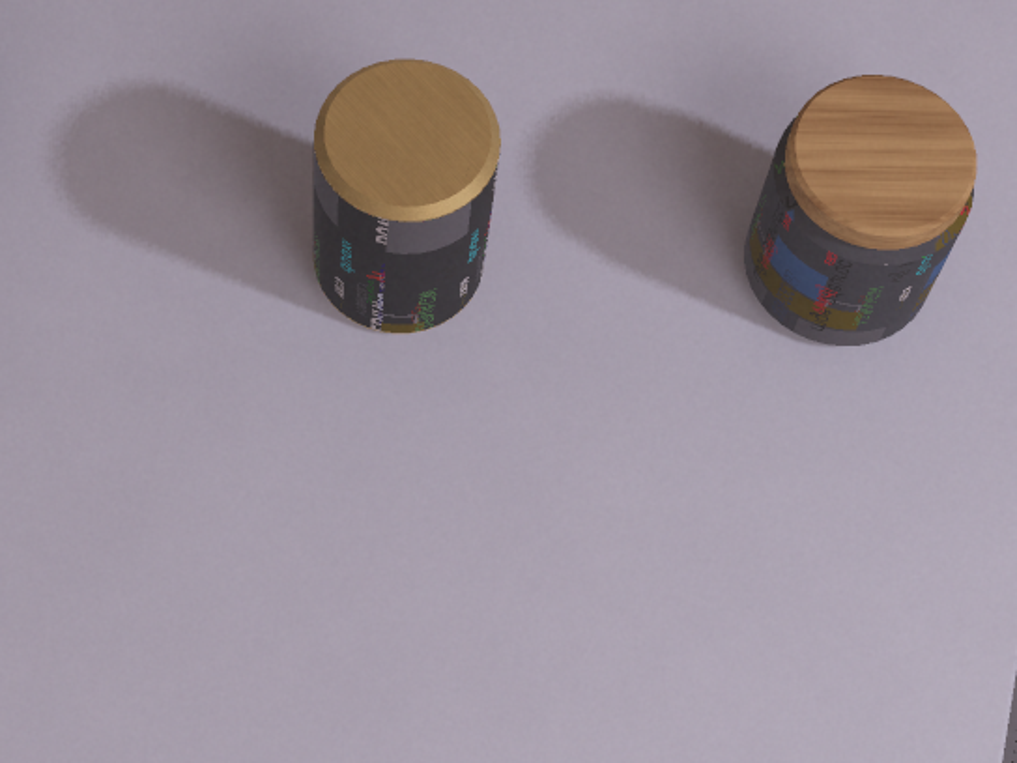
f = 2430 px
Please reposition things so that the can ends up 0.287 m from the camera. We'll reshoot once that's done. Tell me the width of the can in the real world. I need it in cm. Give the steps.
Distance from the camera ~ 96.1 cm
Edge pixels: (315, 196), (492, 196)
Size in pixels = 492 - 315 = 177 px
Real size = distance from the camera * size in pixels / focal length = 96.1 * 177 / 2430 = 7.0 cm
